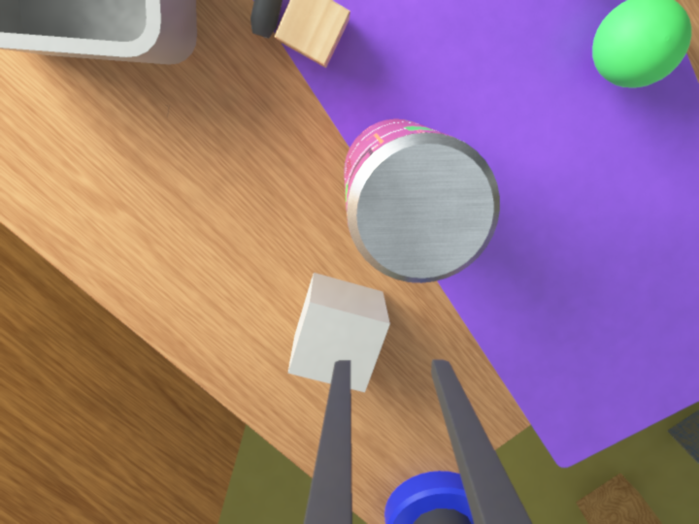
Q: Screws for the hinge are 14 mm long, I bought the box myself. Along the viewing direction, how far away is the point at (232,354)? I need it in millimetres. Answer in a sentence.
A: The camera is separated from the point at (232,354) by 363 mm.
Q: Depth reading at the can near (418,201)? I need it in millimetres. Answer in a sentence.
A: The distance from the camera to the can near (418,201) is 203 mm.
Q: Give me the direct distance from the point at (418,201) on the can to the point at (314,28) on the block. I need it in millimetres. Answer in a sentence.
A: Going straight from the point at (418,201) on the can to the point at (314,28) on the block covers 127 mm.
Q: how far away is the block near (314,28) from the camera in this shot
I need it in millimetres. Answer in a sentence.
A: The range from the camera to the block near (314,28) is 263 mm.
